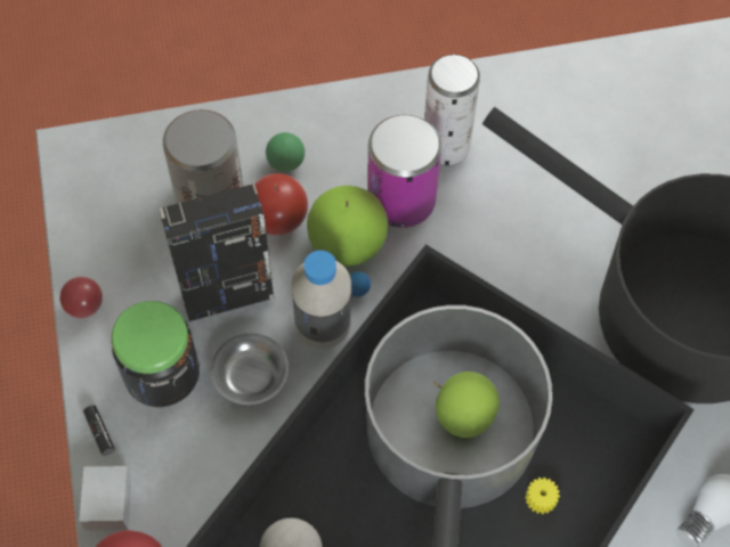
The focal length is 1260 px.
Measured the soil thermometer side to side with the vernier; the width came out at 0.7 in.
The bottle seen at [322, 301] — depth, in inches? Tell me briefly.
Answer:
Approximately 46.9 in.
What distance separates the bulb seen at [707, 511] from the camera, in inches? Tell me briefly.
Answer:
I'd estimate 45.6 in.
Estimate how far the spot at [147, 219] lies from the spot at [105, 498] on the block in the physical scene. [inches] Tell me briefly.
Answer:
Roughly 12.5 in.
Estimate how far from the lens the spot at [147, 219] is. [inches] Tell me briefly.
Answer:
52.8 in from the camera.
